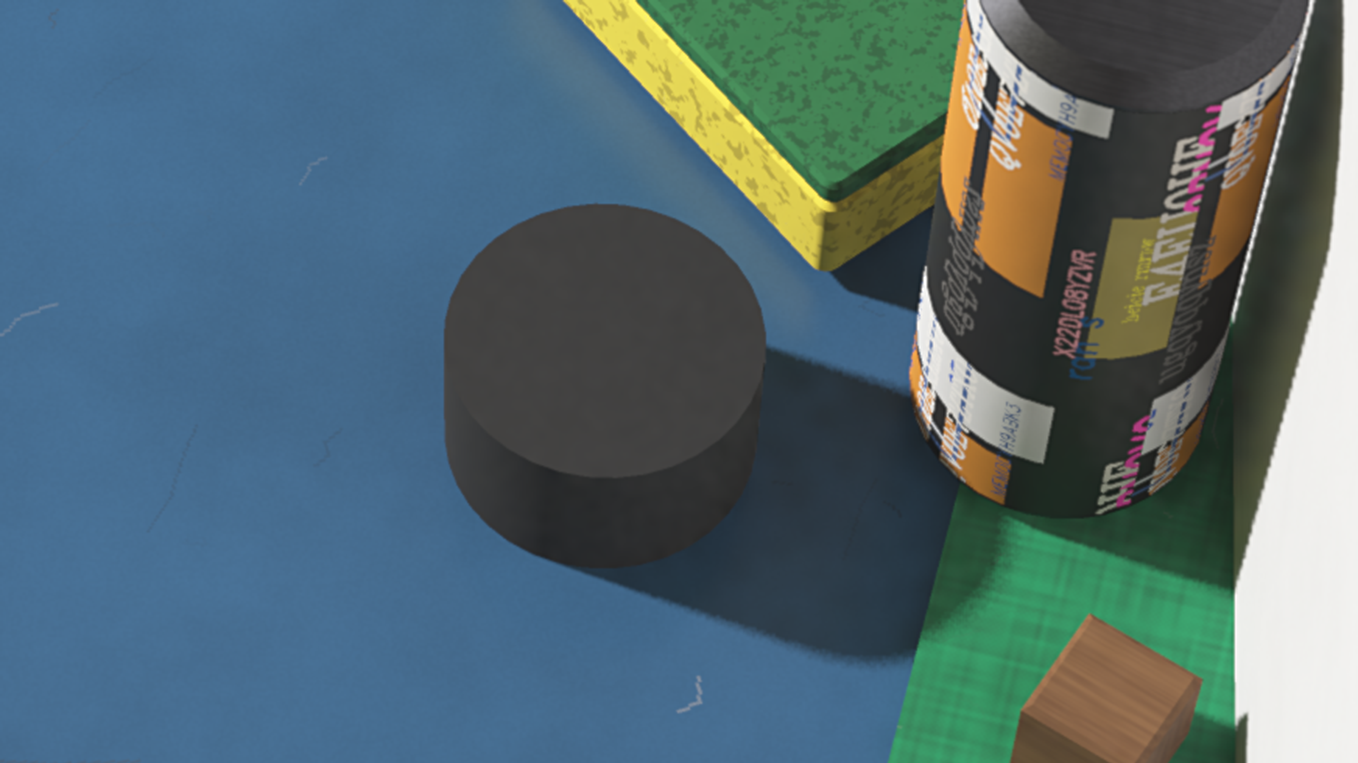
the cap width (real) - 5.4 cm
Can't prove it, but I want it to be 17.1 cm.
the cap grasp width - 5.4 cm
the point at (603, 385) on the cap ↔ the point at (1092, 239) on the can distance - 9.9 cm
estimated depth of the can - 79.3 cm
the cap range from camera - 84.5 cm
